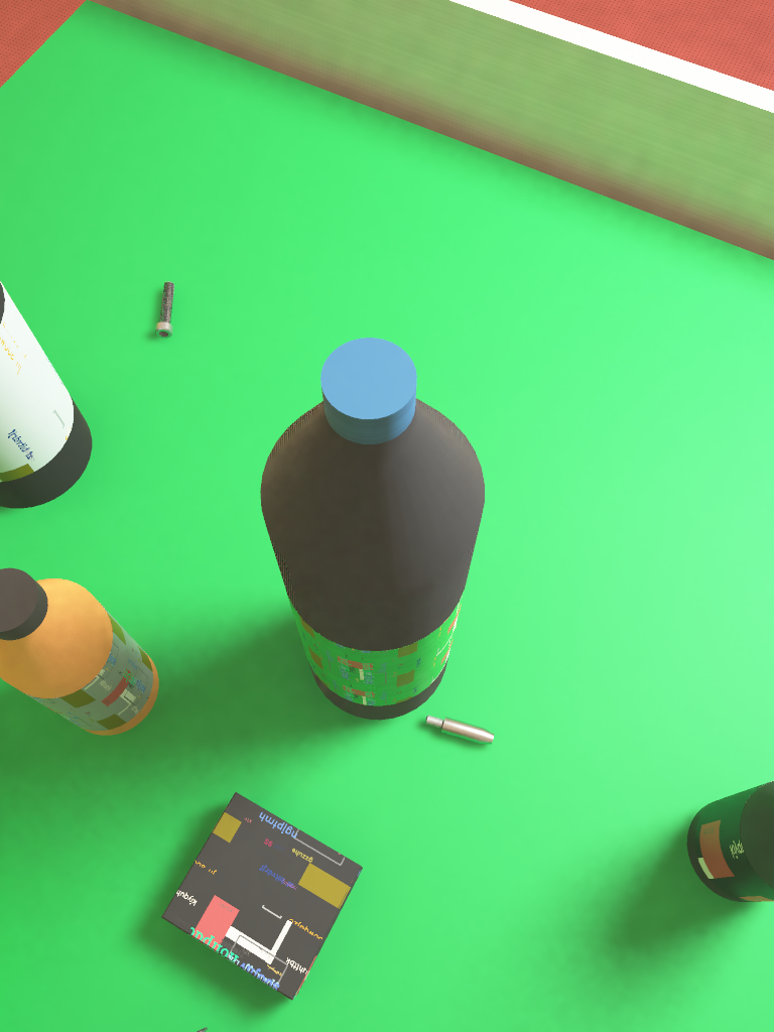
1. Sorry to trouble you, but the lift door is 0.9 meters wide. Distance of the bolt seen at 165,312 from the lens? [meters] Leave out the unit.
0.654
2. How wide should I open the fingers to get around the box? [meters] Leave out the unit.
0.081
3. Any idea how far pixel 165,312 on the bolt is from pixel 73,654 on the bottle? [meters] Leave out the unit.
0.314
